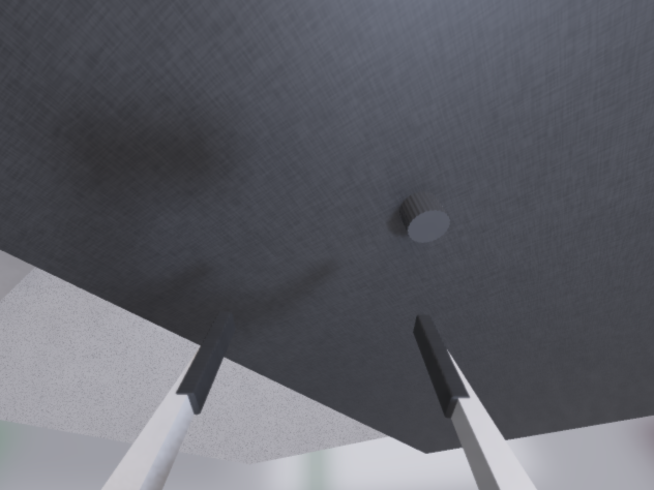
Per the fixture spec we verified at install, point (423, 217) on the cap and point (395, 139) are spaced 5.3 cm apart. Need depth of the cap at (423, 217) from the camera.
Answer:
17.7 cm
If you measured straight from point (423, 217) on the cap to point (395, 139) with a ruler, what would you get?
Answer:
5.3 cm
